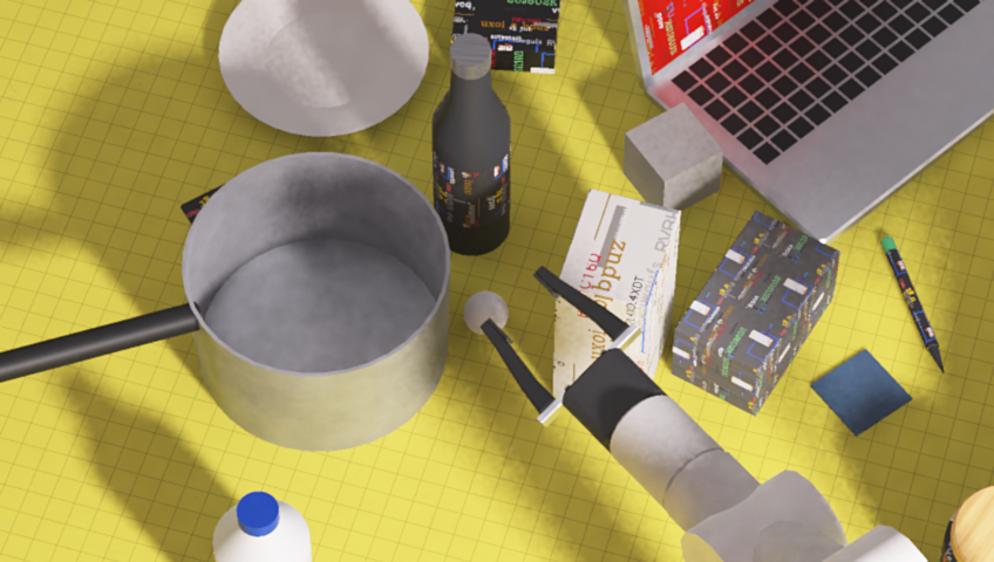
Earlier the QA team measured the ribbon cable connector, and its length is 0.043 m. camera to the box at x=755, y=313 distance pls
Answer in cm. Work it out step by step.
Real span: about 14.2 cm
Opposite edges: (703, 390), (805, 234)
Span in pixels = sqrt((805 - 703)^2 + (390 - 234)^2) = 186 px
Focal length: about 3480 px
Depth = focal length * real span / span in pixels = 3480 * 14.2 / 186 = 265.7 cm
